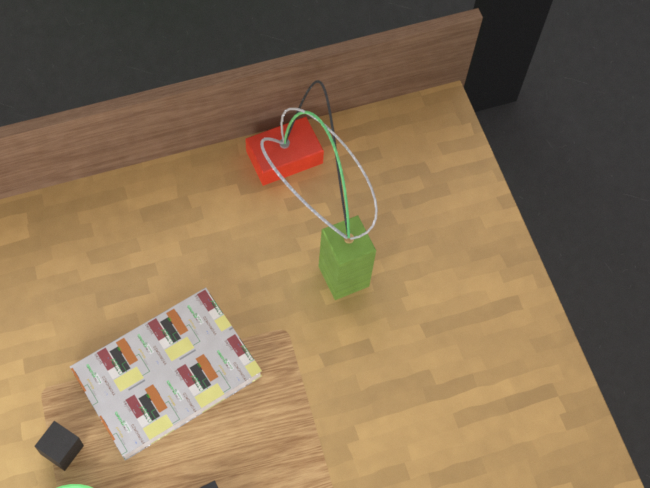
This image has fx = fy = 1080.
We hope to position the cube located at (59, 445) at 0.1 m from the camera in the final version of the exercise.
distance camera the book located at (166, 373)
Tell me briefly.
Around 1.63 m.

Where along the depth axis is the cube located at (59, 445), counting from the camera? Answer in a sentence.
The cube located at (59, 445) sits about 1.56 m away.

